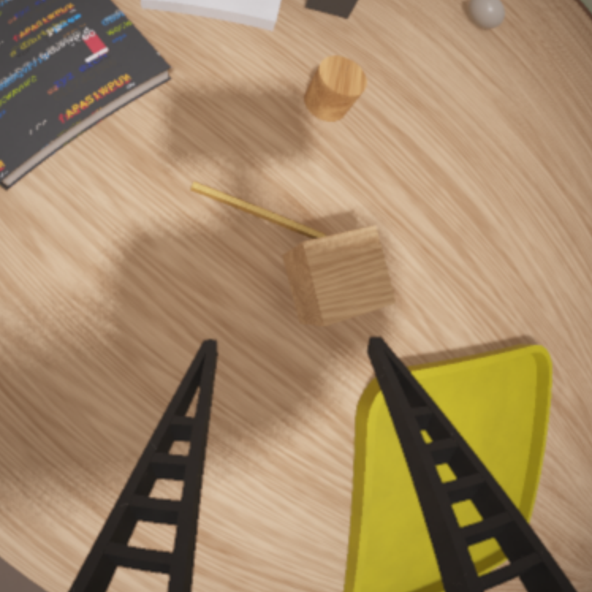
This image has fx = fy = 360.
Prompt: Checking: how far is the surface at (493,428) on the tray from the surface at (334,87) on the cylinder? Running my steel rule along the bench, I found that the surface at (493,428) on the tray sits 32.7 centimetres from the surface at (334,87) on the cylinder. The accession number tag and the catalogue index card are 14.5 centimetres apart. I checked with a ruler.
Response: 32.7 centimetres.

